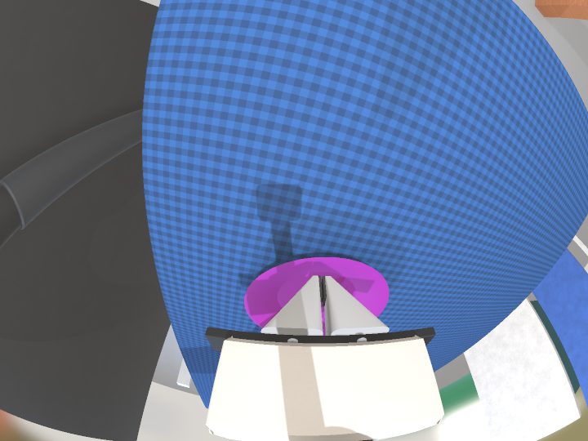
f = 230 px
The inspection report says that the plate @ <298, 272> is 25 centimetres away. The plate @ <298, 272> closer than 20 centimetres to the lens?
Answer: no
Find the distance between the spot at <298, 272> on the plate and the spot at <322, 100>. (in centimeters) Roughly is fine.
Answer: 17 centimetres
